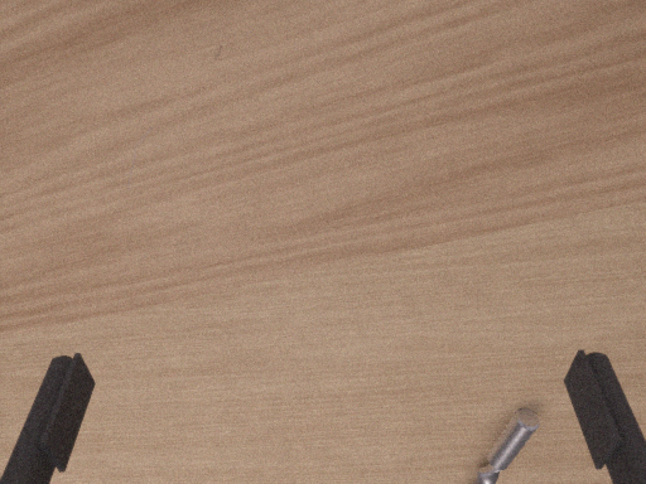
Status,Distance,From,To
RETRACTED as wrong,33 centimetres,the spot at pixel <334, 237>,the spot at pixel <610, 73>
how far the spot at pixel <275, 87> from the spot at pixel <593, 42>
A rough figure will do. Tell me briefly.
8 centimetres
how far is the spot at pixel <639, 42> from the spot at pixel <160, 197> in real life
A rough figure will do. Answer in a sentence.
It's about 13 centimetres.
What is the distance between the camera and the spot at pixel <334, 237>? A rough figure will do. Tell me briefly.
Looks like 18 centimetres.
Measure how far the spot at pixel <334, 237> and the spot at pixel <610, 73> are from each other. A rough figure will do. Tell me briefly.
9 centimetres or so.
